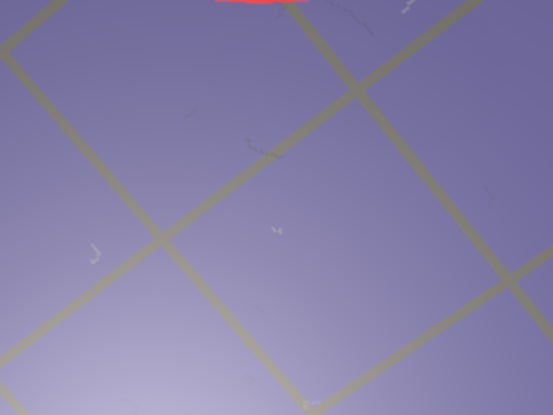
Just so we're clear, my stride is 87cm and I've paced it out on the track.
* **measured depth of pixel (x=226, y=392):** 18cm
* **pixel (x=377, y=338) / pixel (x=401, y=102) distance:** 3cm
